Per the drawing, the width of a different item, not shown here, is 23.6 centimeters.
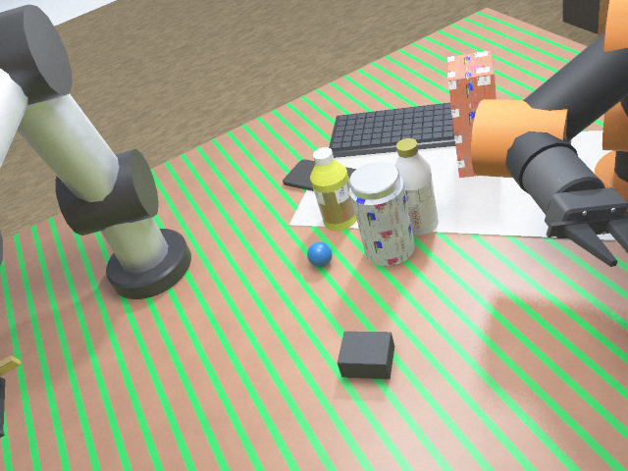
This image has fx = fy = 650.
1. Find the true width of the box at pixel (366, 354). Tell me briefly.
I'd say 7 centimeters.
